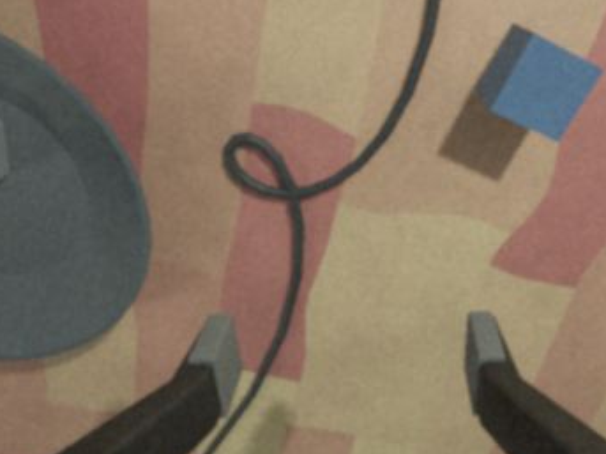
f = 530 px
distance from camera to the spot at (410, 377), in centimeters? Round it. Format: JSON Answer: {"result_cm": 29}
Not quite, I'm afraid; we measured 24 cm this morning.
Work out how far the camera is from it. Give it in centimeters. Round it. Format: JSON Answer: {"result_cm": 24}
